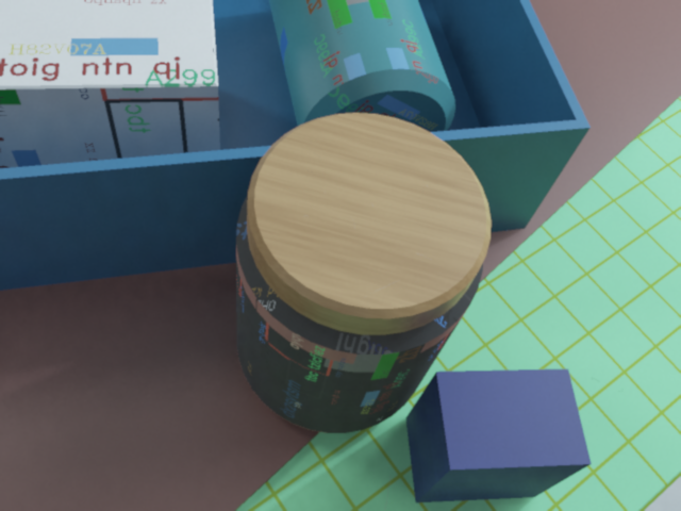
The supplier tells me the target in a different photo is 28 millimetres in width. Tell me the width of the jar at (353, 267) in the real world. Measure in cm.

7.4 centimeters.

